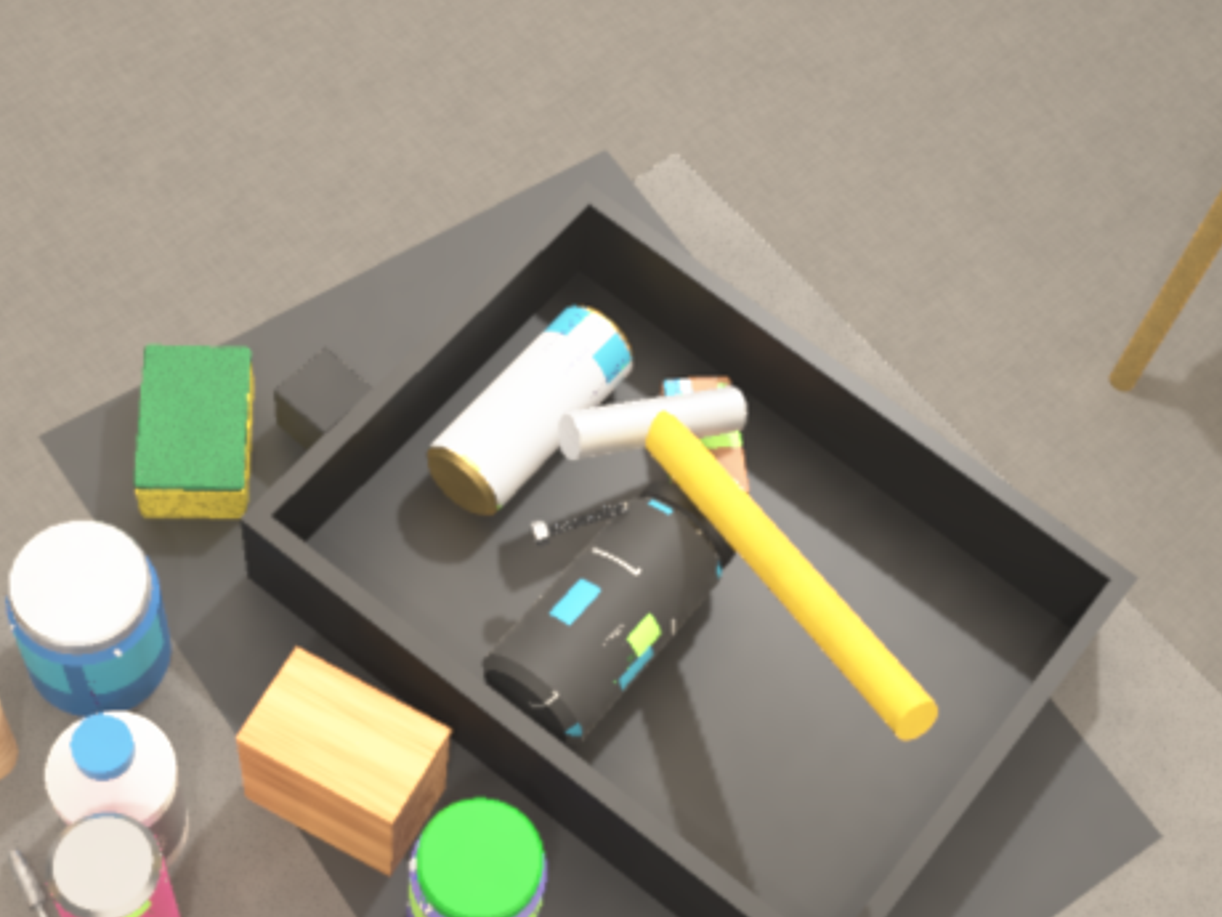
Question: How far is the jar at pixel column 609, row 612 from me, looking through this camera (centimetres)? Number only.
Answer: 114

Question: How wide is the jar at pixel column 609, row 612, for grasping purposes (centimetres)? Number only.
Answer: 7

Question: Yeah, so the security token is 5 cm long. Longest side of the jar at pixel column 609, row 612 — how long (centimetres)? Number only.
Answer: 15

